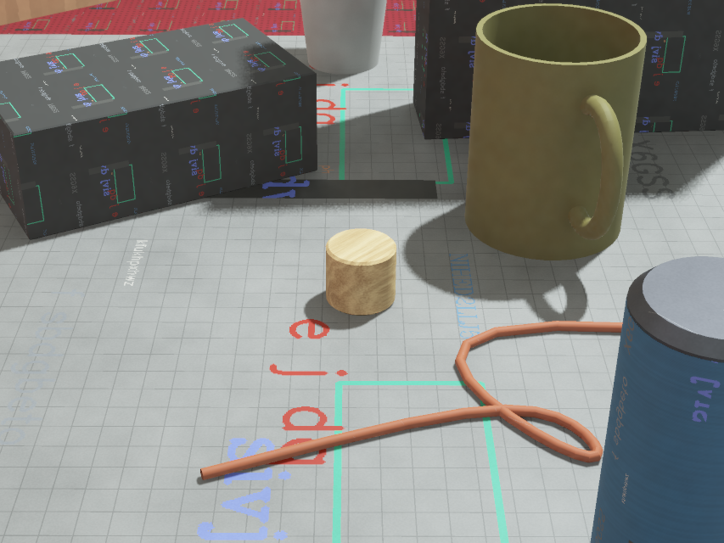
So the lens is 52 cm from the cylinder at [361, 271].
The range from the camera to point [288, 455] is 45 cm.
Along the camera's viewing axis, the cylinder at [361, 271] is 52 cm out.
